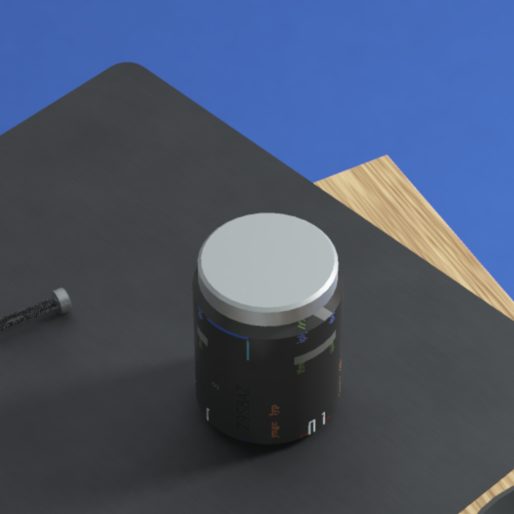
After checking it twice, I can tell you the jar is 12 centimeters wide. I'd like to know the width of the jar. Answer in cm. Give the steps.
Physical size = 12.0 cm (given)
So the width is 12.0 cm.
